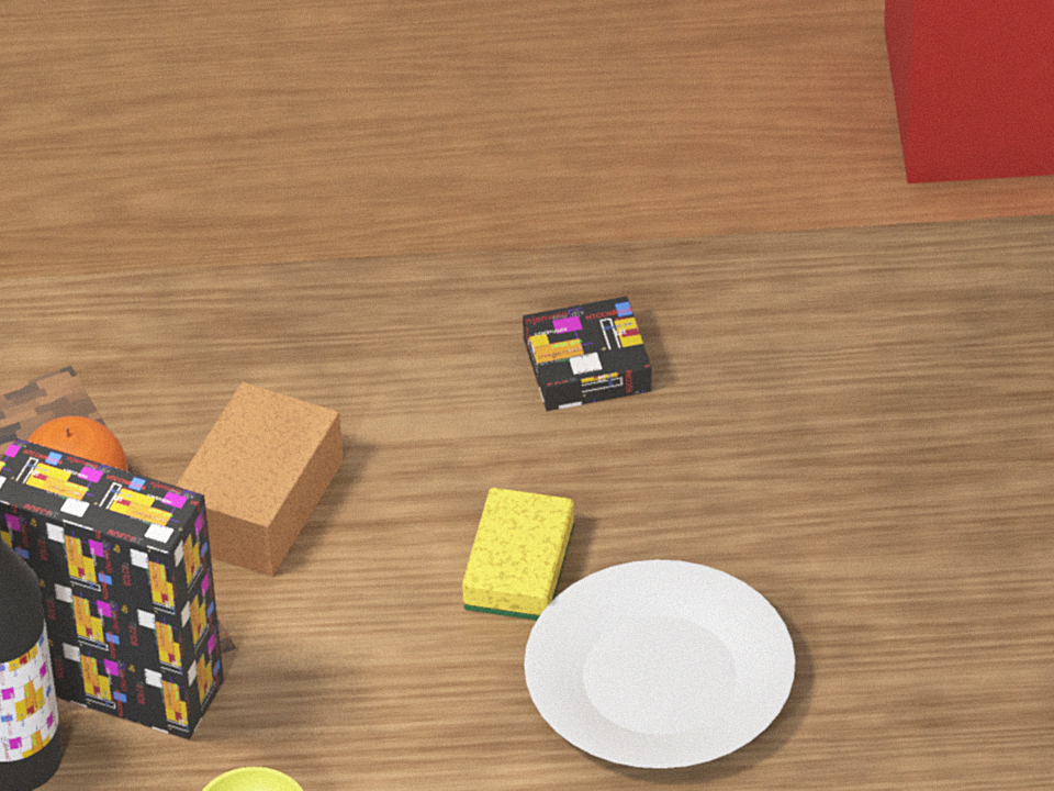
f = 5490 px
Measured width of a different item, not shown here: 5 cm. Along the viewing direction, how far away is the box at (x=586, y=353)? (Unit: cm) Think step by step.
Real span ~ 8.9 cm
Edges: (531, 363), (643, 343)
Apparent span = sqrt((643 - 531)**2 + (363 - 343)**2) = 114 px
Depth = focal length * real span / apparent span = 5490 * 8.9 / 114 = 428.6 cm
